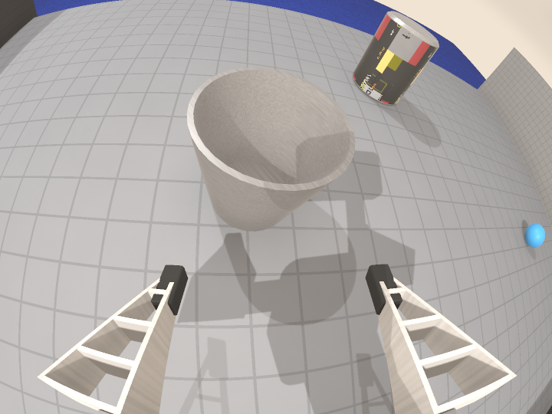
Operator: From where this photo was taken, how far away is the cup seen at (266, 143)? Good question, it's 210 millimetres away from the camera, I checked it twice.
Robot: 210 millimetres
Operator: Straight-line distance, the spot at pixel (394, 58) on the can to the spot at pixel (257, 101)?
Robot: 227 millimetres
